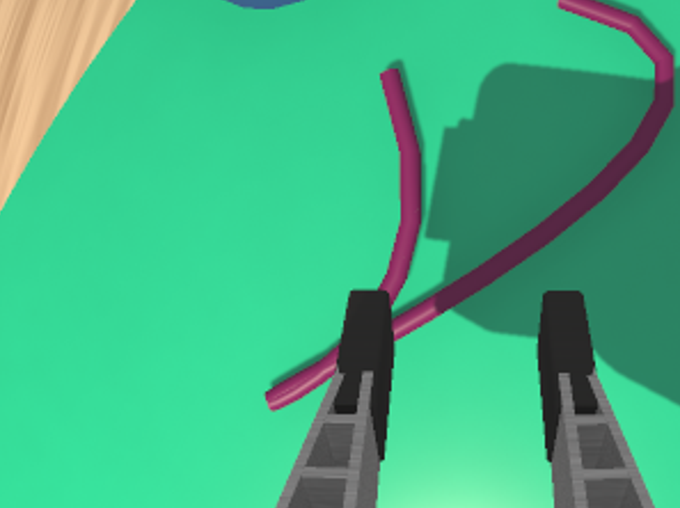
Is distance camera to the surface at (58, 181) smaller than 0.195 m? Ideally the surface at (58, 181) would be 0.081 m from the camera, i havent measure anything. no
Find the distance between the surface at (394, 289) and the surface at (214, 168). 0.079 m
